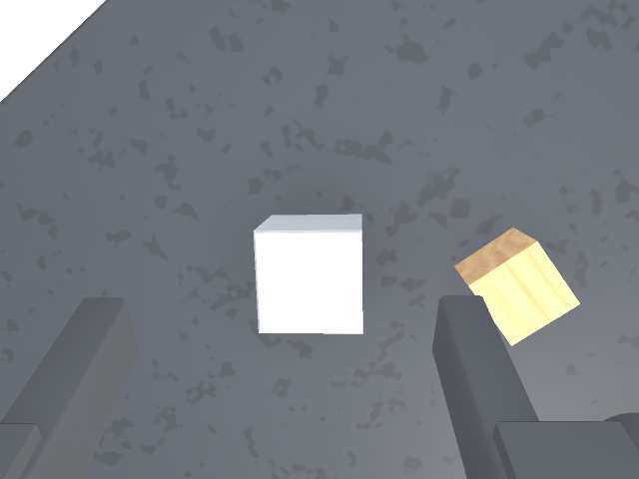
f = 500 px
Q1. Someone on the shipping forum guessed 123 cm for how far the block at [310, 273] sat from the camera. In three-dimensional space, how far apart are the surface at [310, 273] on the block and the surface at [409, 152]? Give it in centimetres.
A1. 6.2 cm

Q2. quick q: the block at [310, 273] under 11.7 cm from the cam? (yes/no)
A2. No

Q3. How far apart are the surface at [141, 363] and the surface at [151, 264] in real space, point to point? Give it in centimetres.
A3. 4.4 cm

